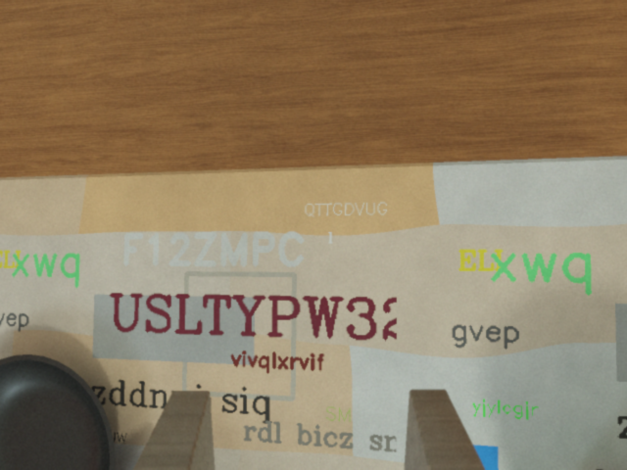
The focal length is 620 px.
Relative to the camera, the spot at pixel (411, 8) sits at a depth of 1.187m.
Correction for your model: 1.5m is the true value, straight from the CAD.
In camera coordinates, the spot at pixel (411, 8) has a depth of 1.5m.
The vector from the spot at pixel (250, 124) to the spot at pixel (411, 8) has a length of 0.487m.
